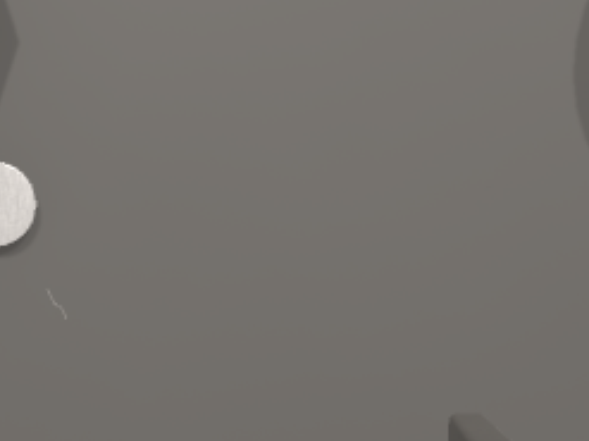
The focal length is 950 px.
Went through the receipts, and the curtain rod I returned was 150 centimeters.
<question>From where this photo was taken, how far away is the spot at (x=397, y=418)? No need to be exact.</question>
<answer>around 22 centimeters</answer>
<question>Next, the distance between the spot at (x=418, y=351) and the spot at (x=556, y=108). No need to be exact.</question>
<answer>around 6 centimeters</answer>
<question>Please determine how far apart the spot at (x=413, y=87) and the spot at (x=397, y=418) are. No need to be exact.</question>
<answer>around 7 centimeters</answer>
